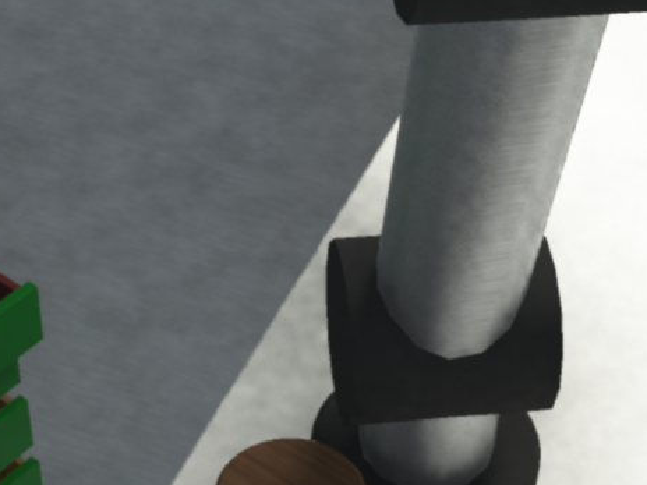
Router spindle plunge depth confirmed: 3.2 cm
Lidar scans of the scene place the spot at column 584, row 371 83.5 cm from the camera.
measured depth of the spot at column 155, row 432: 168.9 cm
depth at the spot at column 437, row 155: 58.5 cm
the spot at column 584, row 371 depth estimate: 83.5 cm
